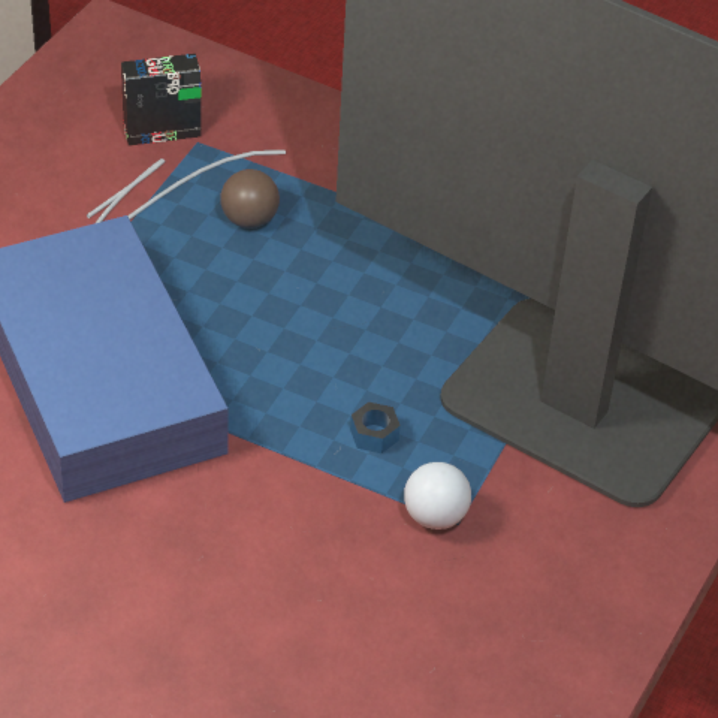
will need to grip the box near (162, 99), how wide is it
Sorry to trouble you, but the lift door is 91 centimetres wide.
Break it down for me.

Distance ≈ 209.1 cm
Endpoints: (123, 103), (199, 95)
Size in pixels = √((199 − 123)² + (103 − 95)²) = 76 px
Focal length ≈ 2120 px
True size = distance × size in pixels ÷ focal length = 209.1 × 76 ÷ 2120 = 7.5 cm
